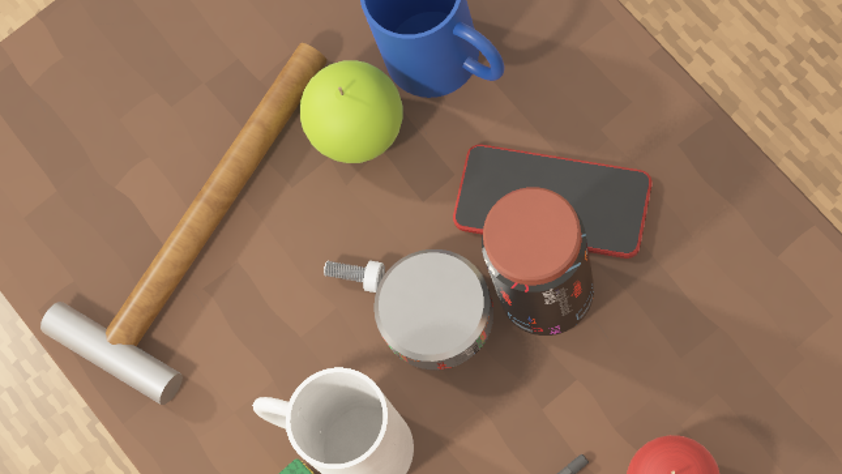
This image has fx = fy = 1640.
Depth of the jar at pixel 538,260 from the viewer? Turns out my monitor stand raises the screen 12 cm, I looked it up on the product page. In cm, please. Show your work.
Physical size ~ 6.7 cm
Edges: (492, 278), (587, 244)
Apparent size = sqrt((587 - 492)**2 + (278 - 244)**2) = 101 px
Distance = focal length * physical size / apparent size = 1640 * 6.7 / 101 = 108.8 cm
